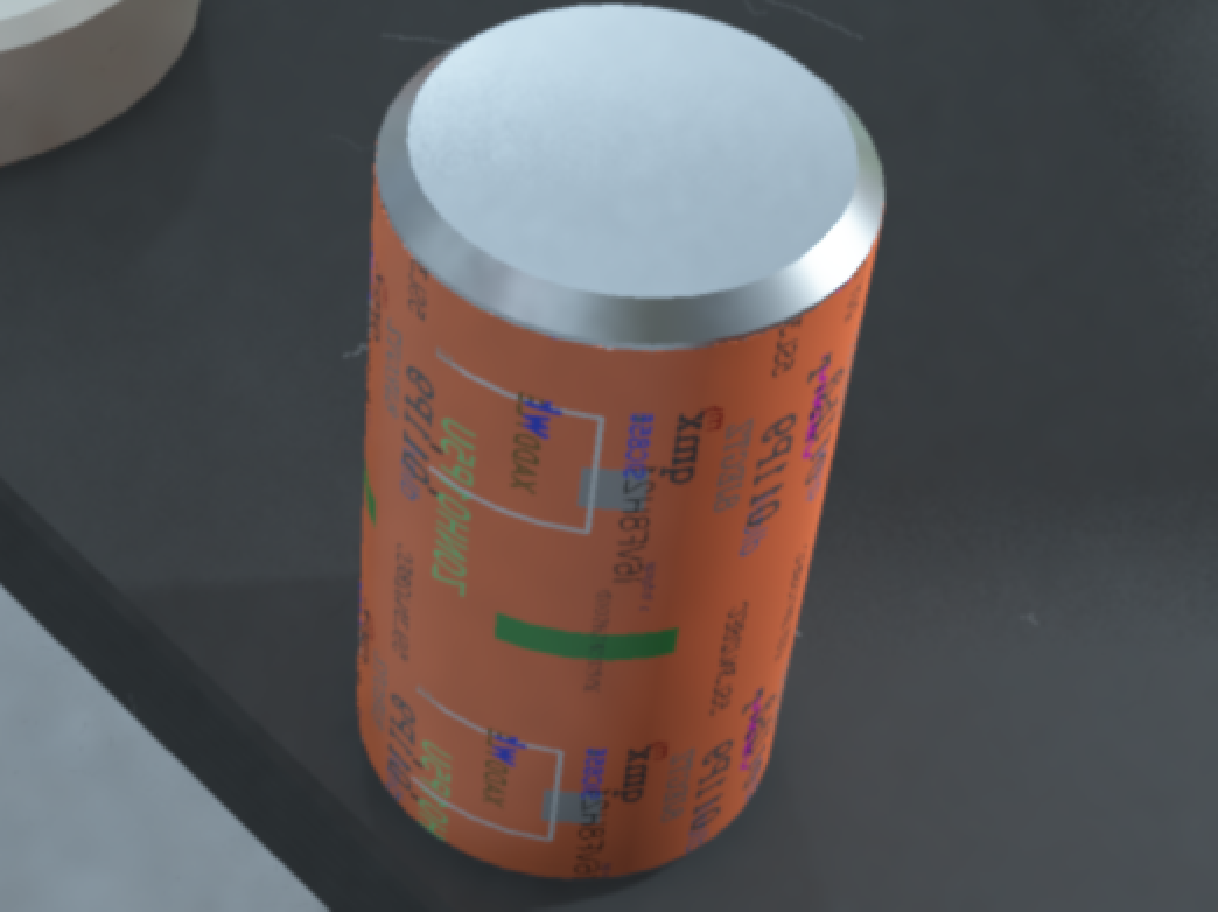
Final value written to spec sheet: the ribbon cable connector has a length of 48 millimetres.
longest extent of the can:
131 millimetres
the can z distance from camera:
337 millimetres
